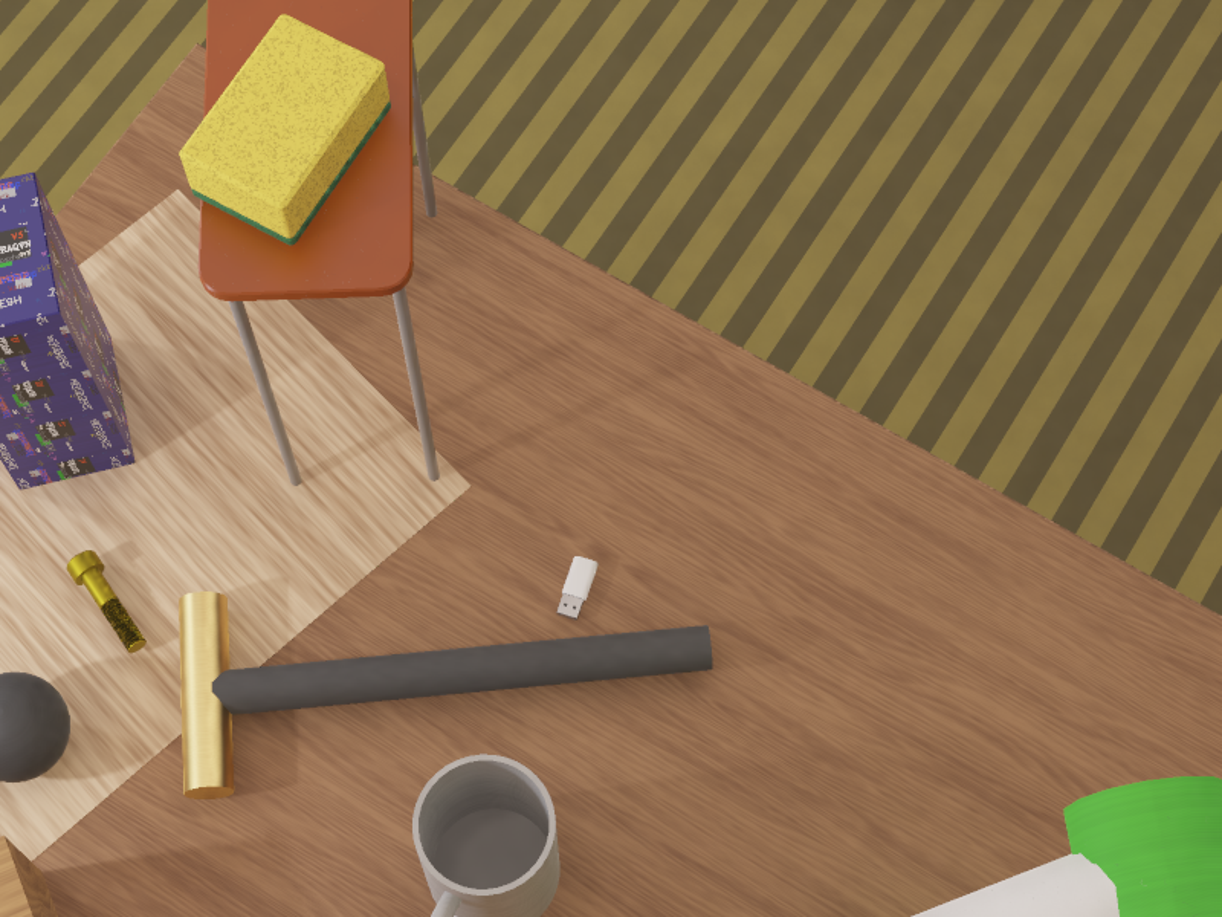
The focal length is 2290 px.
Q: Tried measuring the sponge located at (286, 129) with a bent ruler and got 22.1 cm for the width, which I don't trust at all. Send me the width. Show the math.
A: Depth: about 105.3 cm
Opposite edges: (227, 86), (346, 169)
Apparent size = sqrt((346 - 227)^2 + (169 - 86)^2) = 145 px
Physical size = depth * apparent size / focal length = 105.3 * 145 / 2290 = 6.7 cm
